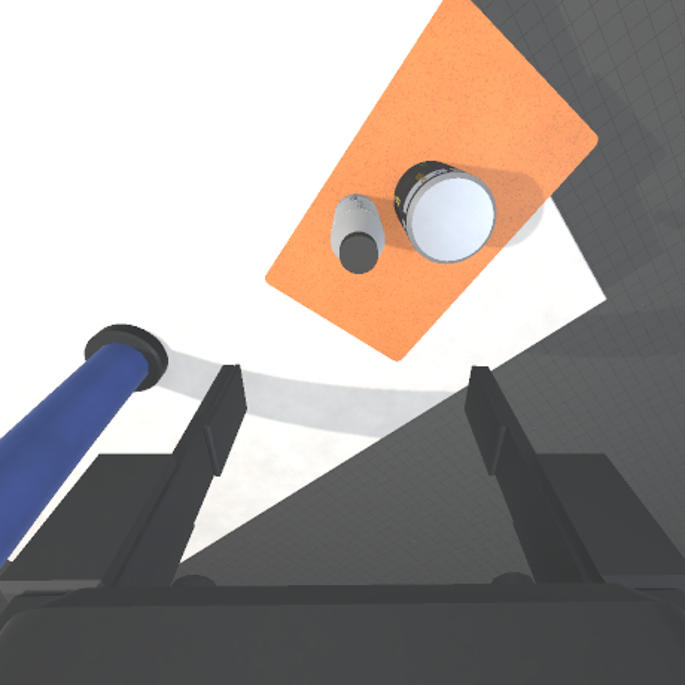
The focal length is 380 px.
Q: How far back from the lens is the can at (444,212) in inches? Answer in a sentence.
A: The scene depth at the can at (444,212) is 11.4 inches.
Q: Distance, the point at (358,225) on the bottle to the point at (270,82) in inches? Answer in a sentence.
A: In the real scene, the point at (358,225) on the bottle and the point at (270,82) are separated by 6.8 inches, point to point.
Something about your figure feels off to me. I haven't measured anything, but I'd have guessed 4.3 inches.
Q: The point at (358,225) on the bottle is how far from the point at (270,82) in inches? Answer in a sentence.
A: In the real scene, the point at (358,225) on the bottle and the point at (270,82) are separated by 6.8 inches, point to point.
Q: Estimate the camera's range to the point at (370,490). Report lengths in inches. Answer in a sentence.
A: The distance from the camera to the point at (370,490) is 65.6 inches.
